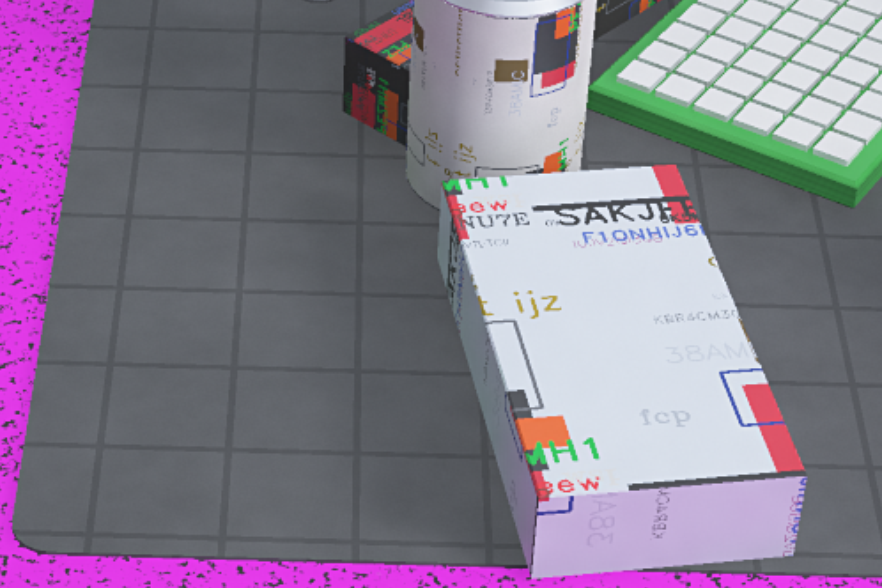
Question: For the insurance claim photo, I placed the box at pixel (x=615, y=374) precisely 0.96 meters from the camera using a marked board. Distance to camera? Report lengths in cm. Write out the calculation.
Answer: Distance ≈ 96.0 cm (from the question)
Answer: 96.0 cm
